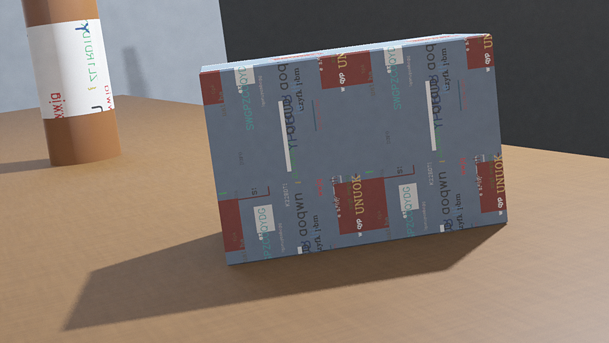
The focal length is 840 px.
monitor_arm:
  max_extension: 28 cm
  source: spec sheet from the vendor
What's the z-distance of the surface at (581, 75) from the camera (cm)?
I'd say 77.3 cm.

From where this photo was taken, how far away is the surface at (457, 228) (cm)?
33.6 cm or so.

